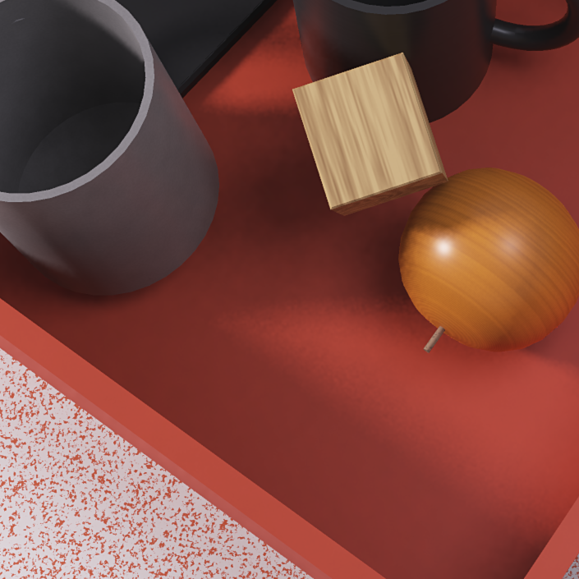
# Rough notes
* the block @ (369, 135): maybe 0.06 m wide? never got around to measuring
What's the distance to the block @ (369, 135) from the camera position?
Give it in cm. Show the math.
Physical size: about 4.0 cm
Edges: (313, 153), (426, 116)
Apparent size = sqrt((426 - 313)^2 + (153 - 116)^2) = 119 px
Focal length: about 1650 px
Depth = focal length * physical size / apparent size = 1650 * 4.0 / 119 = 55.5 cm
